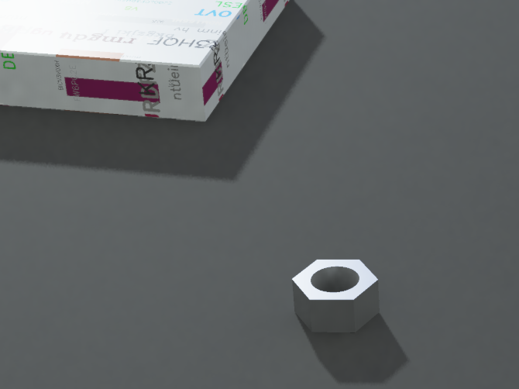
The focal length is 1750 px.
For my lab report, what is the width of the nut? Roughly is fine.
1 inch

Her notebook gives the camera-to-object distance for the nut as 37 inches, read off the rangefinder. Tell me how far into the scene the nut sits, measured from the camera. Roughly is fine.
37 inches

